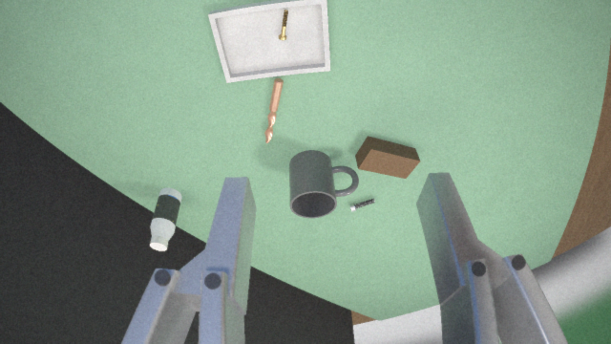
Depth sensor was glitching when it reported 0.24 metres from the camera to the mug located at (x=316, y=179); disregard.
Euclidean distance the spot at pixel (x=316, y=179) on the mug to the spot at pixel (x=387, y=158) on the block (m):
0.11
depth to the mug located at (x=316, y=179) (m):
0.42
